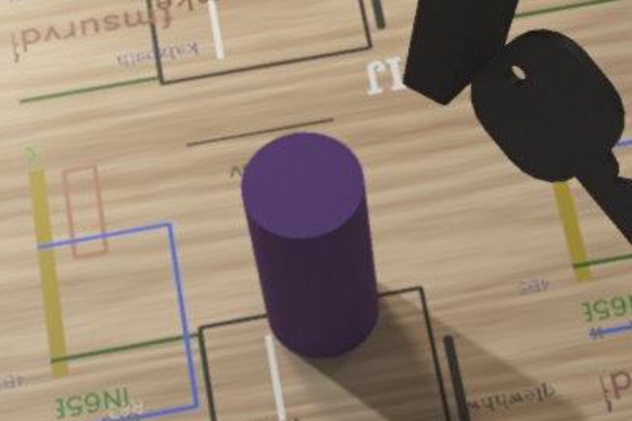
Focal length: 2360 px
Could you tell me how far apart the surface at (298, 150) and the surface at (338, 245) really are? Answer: Approximately 3.1 cm.
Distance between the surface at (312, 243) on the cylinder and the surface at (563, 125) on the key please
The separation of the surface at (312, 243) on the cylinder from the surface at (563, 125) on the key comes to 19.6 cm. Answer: 19.6 cm.
